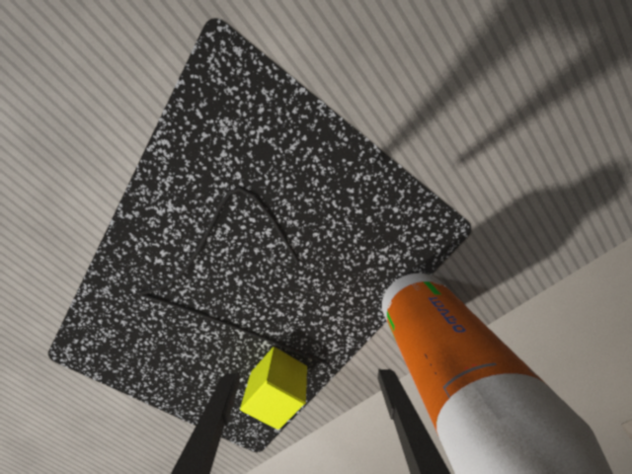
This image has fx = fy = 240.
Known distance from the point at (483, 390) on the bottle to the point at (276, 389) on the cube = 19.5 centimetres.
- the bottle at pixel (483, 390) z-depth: 14.1 centimetres.
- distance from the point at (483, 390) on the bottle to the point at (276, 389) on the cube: 19.5 centimetres.
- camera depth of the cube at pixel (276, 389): 25.6 centimetres.
